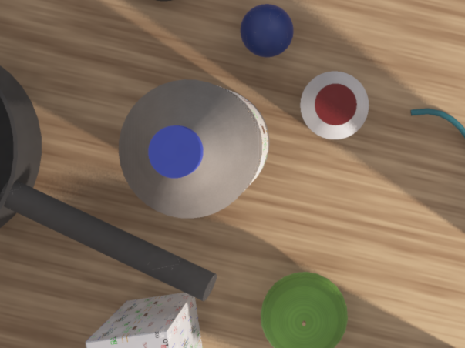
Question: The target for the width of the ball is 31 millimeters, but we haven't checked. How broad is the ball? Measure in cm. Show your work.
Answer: Distance from the camera ~ 98.2 cm
Edge pixels: (240, 33), (292, 27)
Span in pixels = sqrt((292 - 240)**2 + (33 - 27)**2) = 52 px
Focal length ~ 1240 px
Actual span = distance from the camera * span in pixels / focal length = 98.2 * 52 / 1240 = 4.1 cm
